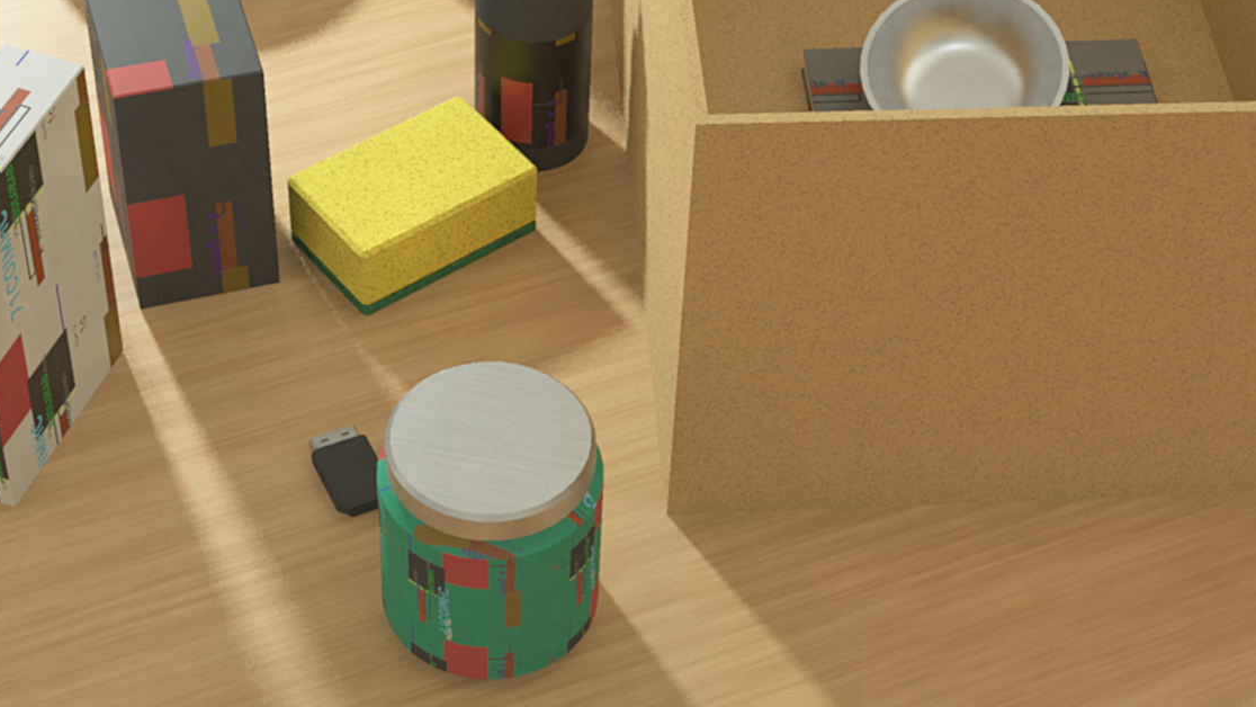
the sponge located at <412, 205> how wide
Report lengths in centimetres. About 7 cm.
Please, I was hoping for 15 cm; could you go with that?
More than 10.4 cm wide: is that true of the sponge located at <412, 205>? No.
